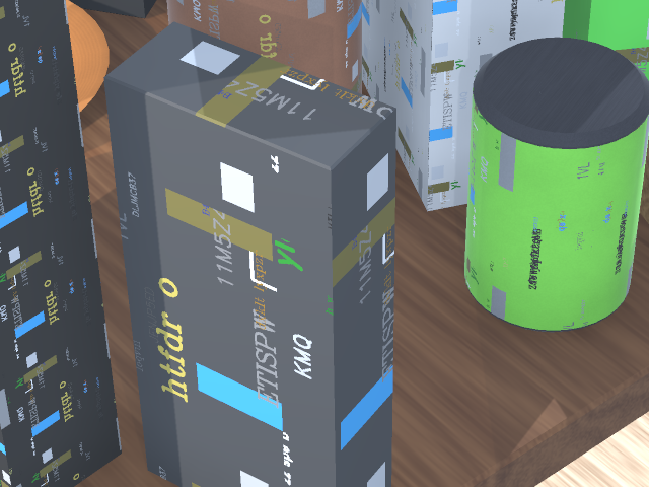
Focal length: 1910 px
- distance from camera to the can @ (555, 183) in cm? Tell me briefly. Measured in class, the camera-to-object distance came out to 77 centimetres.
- Using the given value, 77 cm.
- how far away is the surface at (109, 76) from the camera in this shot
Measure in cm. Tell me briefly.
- Depth: 64.2 cm.
